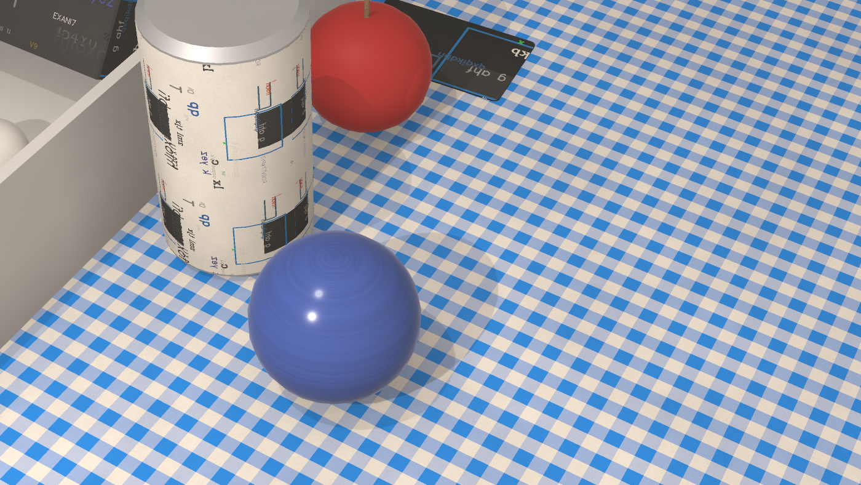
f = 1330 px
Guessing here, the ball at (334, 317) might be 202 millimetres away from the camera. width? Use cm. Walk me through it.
Depth ≈ 49.8 cm
Opposite edges: (257, 355), (411, 278)
Apparent span = sqrt((411 - 257)^2 + (355 - 278)^2) = 172 px
True span = depth * apparent span / focal length = 49.8 * 172 / 1330 = 6.4 cm
